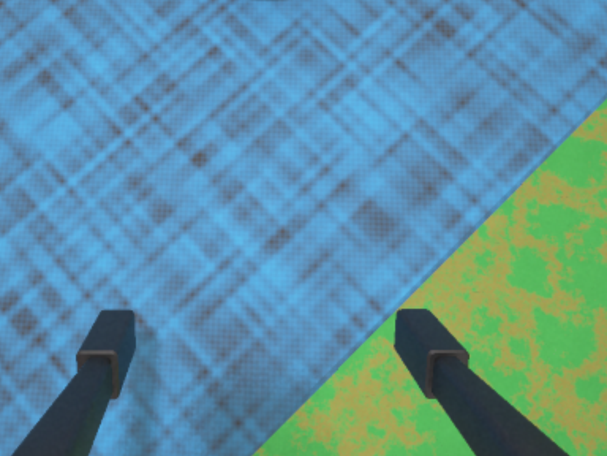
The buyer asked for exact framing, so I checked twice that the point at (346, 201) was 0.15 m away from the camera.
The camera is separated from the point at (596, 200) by 0.97 m.
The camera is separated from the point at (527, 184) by 0.96 m.
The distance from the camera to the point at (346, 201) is 0.15 m.
